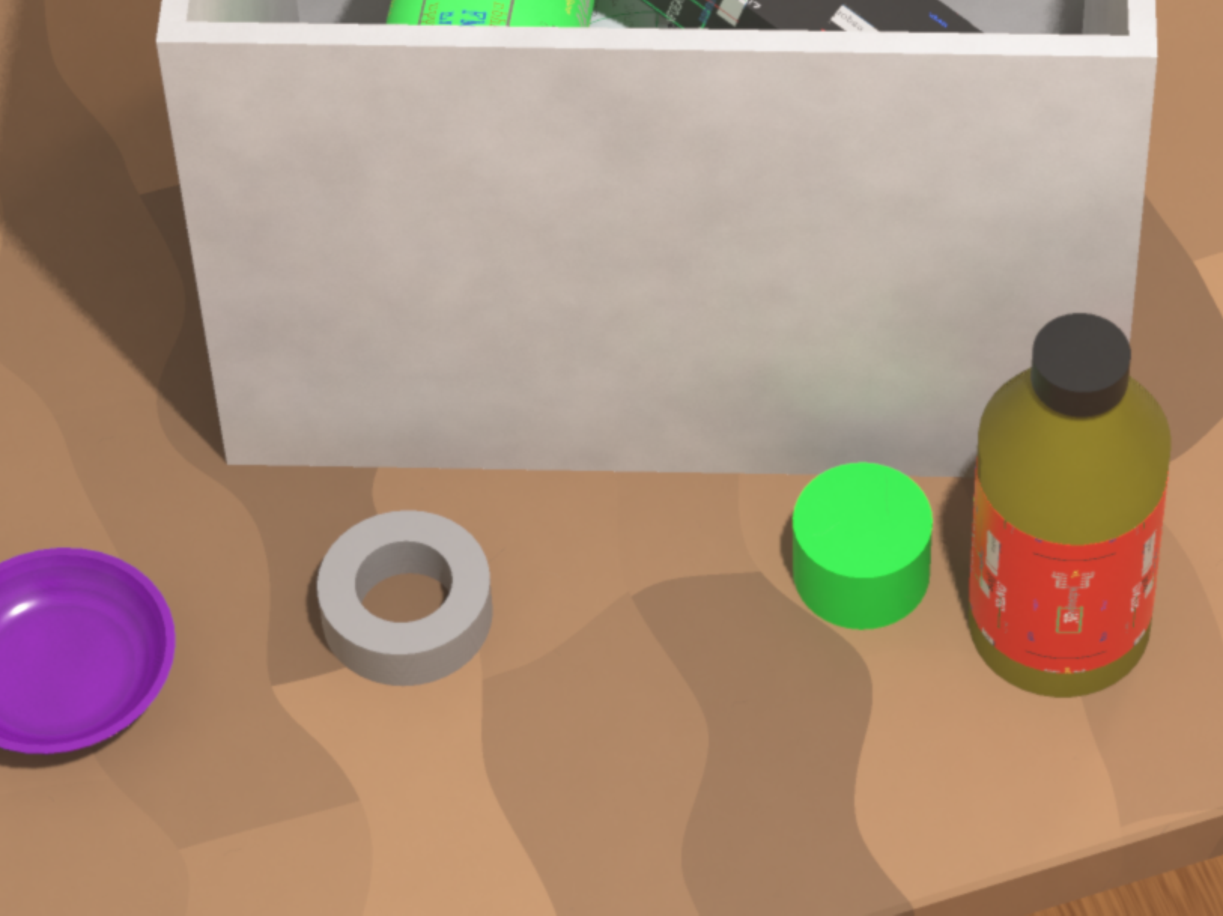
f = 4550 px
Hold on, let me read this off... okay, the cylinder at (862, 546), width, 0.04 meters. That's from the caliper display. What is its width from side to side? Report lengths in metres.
0.04
